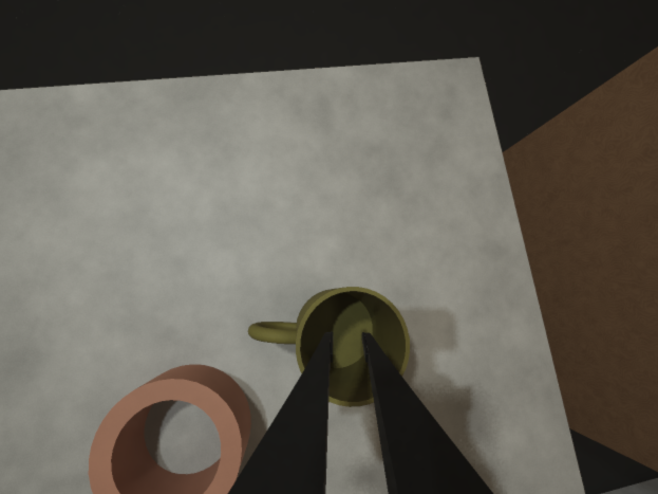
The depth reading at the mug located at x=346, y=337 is 11.4 inches.
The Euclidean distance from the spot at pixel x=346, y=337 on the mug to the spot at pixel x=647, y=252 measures 19.5 inches.
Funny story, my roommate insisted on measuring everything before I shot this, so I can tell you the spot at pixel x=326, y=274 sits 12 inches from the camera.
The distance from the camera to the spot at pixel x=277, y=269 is 11.8 inches.
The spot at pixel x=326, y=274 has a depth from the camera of 12 inches.
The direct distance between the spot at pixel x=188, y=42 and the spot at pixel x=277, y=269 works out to 50.5 inches.
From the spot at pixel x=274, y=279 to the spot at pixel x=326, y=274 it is 2.1 inches.
